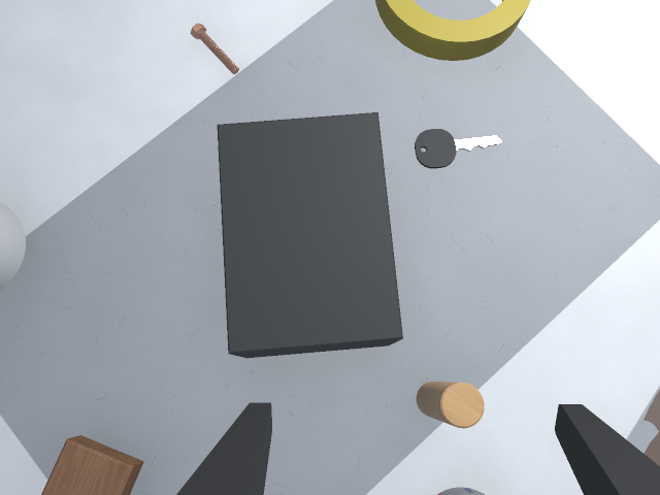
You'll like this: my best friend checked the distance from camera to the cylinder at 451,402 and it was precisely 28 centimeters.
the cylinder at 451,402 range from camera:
28 centimeters
